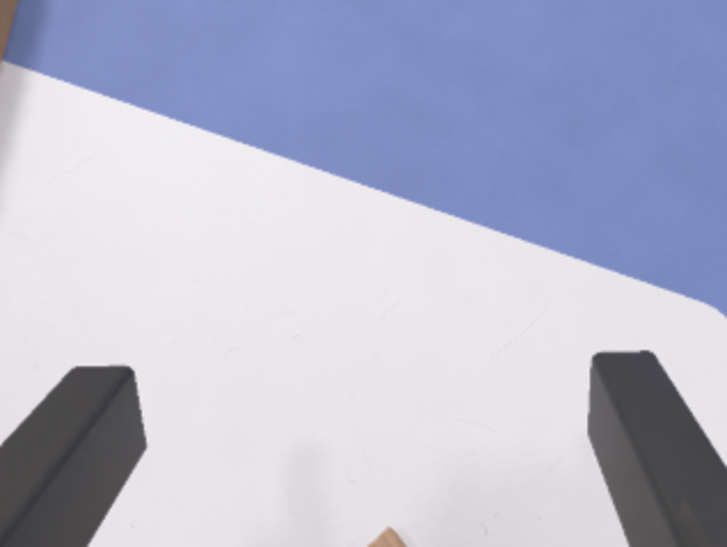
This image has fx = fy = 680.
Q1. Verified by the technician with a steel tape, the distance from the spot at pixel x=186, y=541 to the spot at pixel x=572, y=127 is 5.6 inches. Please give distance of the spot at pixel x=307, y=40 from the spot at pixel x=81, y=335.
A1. Straight line: 4.2 inches.

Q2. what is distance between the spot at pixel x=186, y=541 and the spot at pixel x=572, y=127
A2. Straight line: 5.6 inches.

